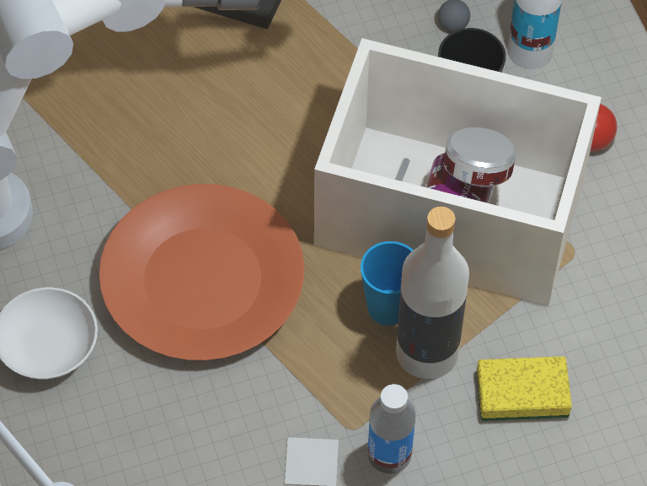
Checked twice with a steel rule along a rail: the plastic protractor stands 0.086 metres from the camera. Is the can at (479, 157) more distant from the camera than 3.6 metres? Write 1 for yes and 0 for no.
0
